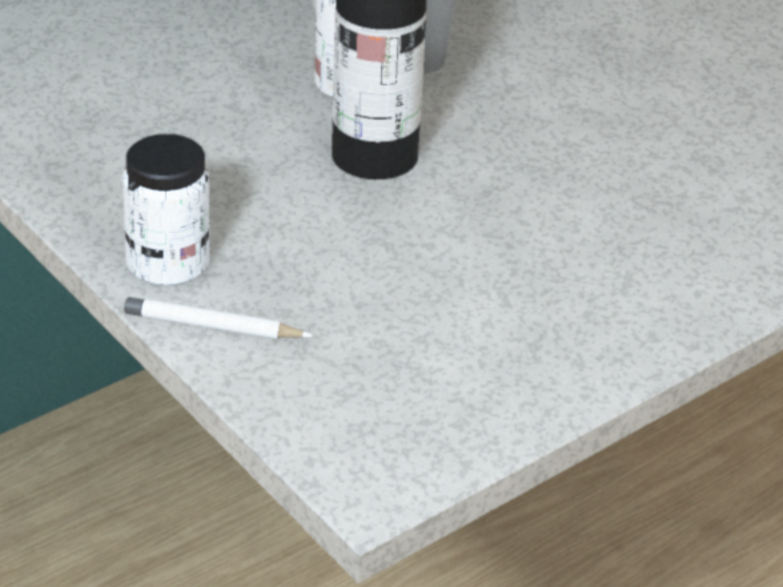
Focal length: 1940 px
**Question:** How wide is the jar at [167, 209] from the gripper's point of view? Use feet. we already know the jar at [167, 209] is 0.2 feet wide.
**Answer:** 0.2 feet

